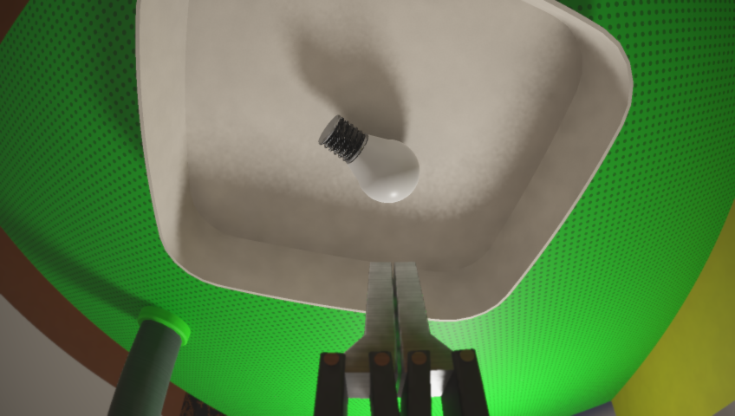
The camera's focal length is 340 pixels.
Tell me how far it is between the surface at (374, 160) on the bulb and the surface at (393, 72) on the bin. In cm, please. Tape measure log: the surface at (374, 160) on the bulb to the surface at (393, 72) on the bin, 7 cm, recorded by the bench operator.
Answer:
7 centimetres
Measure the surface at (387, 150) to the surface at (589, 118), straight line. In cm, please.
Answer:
Approx. 16.8 centimetres
